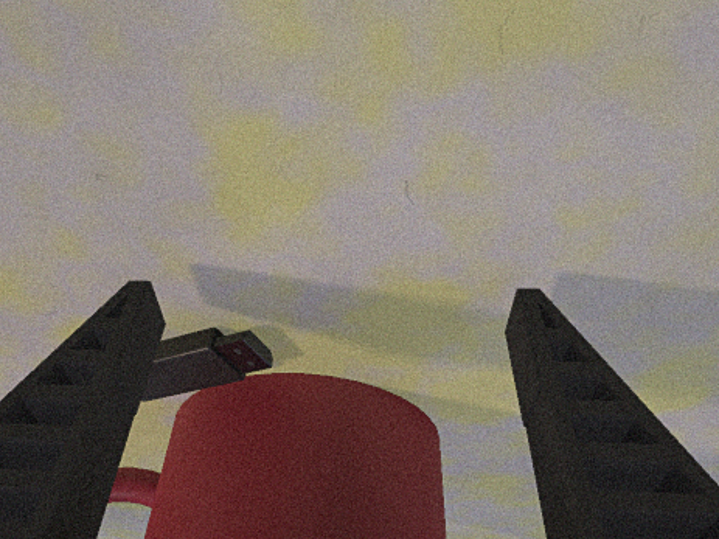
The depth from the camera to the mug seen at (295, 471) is 15 centimeters.
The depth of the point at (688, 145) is 10.5 centimeters.
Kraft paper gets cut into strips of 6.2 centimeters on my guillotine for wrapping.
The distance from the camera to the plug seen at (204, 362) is 15.2 centimeters.
